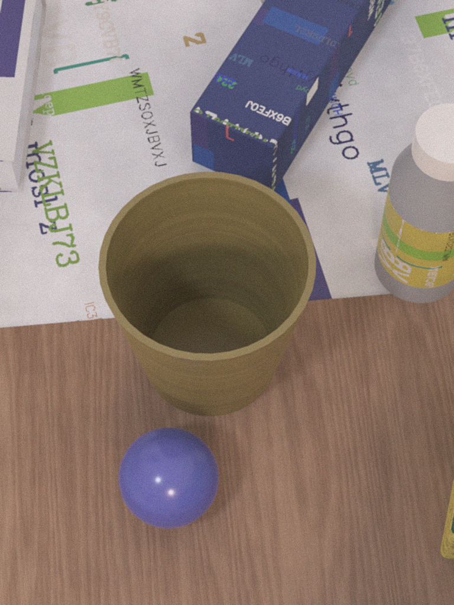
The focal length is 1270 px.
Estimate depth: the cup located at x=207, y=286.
Somewhere near 59.6 centimeters.
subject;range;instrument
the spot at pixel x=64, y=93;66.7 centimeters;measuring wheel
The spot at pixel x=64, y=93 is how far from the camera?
Depth: 66.7 centimeters.
